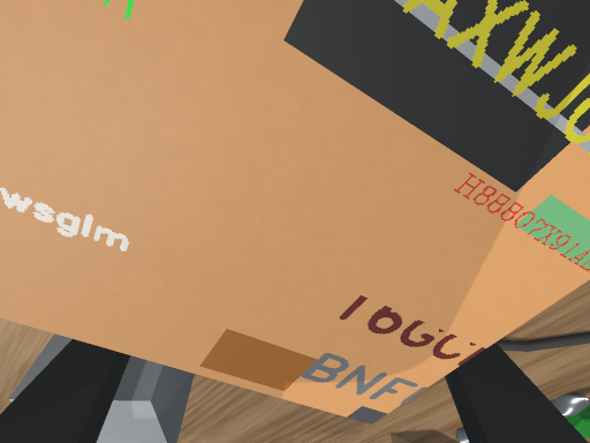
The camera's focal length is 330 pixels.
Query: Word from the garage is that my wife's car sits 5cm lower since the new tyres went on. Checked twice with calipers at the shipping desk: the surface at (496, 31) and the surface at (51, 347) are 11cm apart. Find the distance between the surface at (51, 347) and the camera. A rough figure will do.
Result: About 9cm
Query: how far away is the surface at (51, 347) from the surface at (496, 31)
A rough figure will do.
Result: 11cm
